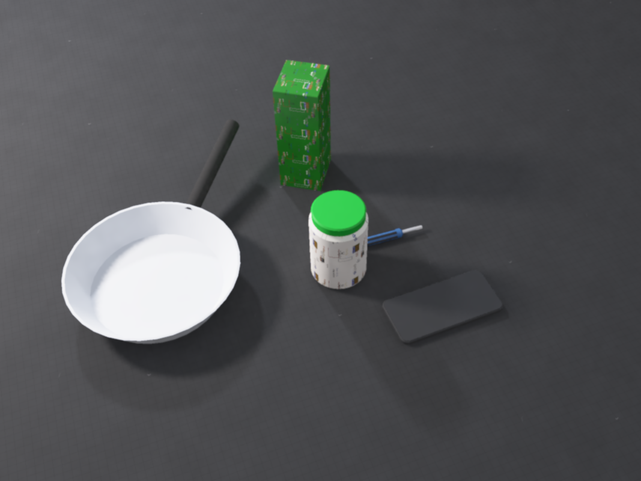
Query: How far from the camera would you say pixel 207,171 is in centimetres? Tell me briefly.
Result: 110.7cm or so.
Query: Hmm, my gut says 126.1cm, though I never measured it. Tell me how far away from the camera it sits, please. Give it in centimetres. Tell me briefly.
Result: About 110.7cm.
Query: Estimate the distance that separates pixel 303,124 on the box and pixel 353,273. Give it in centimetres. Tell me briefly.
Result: That's roughly 23cm.
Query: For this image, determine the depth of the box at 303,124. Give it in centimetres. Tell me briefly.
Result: Estimated at 105.6cm.
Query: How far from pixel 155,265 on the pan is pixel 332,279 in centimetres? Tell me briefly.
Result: It comes to 25.9cm.
